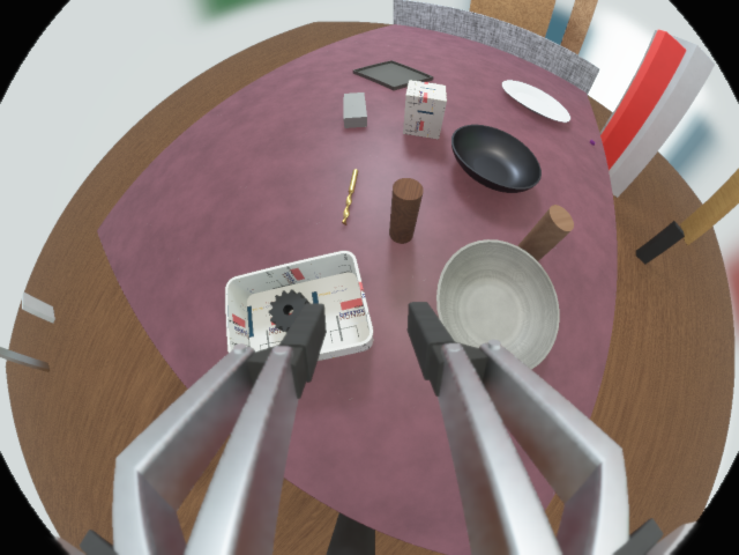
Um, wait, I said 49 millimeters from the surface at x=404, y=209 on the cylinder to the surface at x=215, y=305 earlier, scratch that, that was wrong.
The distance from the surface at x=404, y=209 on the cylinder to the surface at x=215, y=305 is 262 millimeters.
